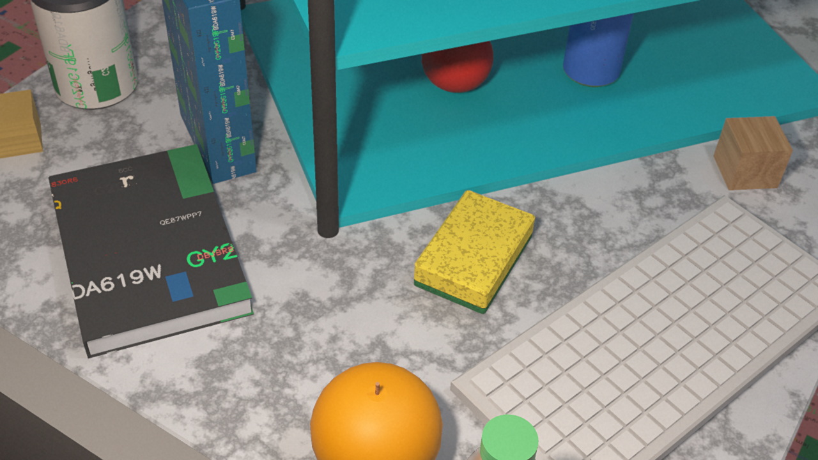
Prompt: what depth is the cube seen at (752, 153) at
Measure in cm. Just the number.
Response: 84.9

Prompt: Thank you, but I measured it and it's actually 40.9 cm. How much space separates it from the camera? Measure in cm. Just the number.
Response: 40.9

